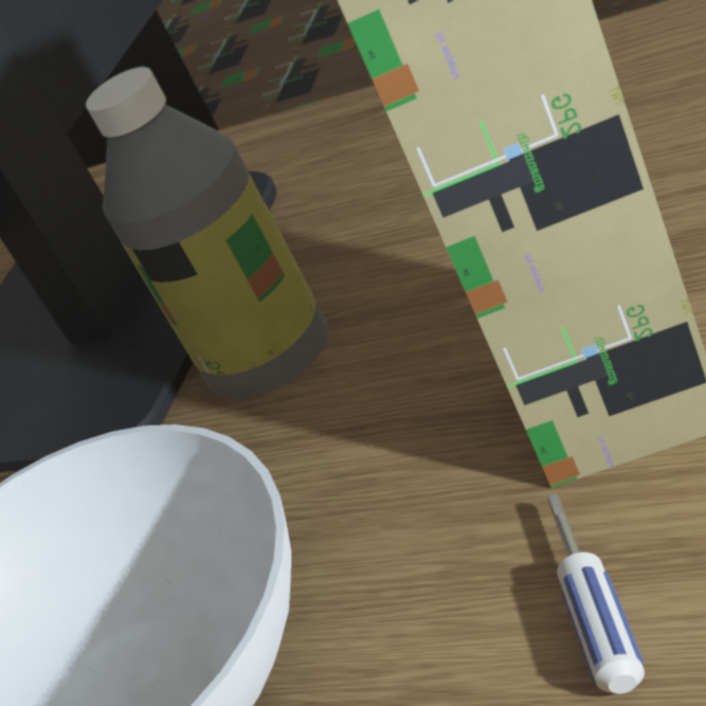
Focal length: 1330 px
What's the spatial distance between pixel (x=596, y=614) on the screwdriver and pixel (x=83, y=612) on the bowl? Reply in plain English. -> Measured in 3D, the distance from pixel (x=596, y=614) on the screwdriver to pixel (x=83, y=612) on the bowl is 204 millimeters.
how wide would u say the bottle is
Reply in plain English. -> For the bottle, the width is 61 millimeters.
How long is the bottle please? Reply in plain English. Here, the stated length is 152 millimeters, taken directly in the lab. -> The overall length of the bottle works out to 152 millimeters.
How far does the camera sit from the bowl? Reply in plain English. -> In camera coordinates, the bowl has a depth of 522 millimeters.
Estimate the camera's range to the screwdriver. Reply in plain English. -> Measured from the camera, the screwdriver is 400 millimeters away.
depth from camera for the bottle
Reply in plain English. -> The depth of the bottle is 547 millimeters.
